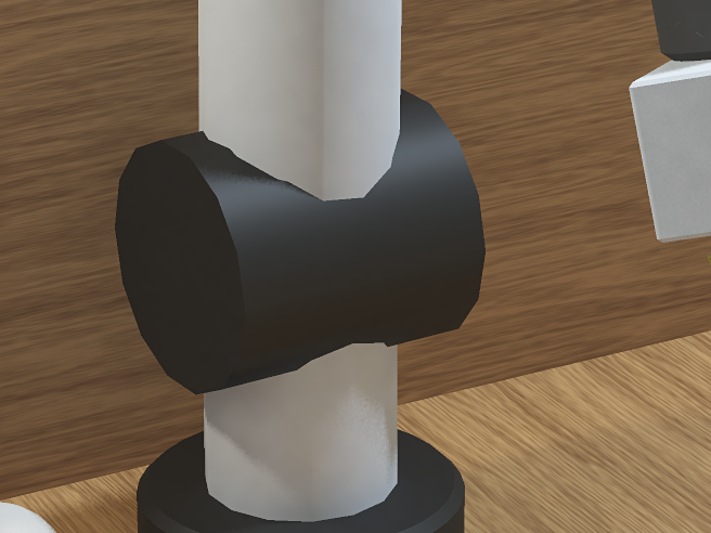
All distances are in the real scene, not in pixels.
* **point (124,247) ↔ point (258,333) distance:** 0.09 metres
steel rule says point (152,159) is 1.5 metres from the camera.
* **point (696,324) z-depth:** 1.78 metres
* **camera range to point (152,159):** 1.5 metres
